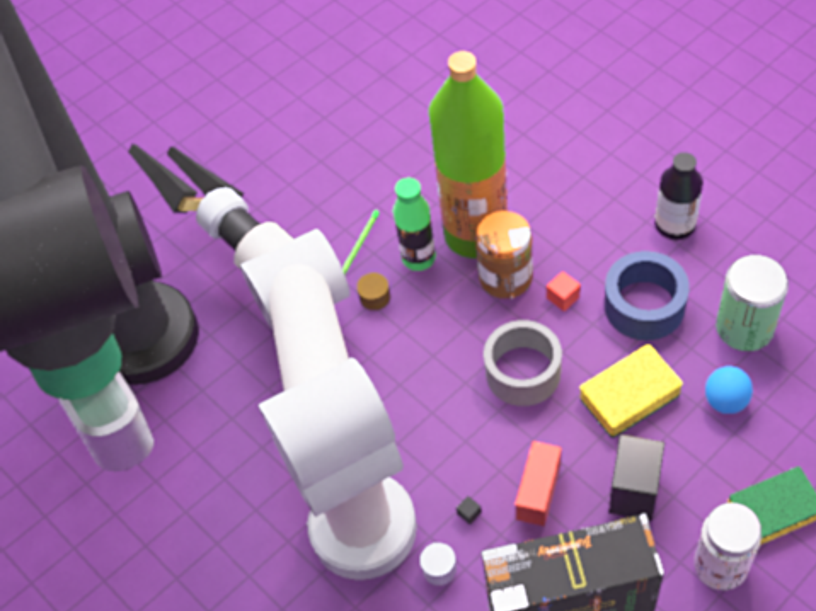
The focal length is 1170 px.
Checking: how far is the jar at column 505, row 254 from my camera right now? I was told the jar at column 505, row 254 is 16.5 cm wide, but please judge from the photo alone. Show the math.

Real span: about 6.7 cm
Edges: (477, 255), (532, 255)
Span in the image = 532 - 477 = 55 px
Depth = focal length * real span / span in the image = 1170 * 6.7 / 55 = 142.5 cm
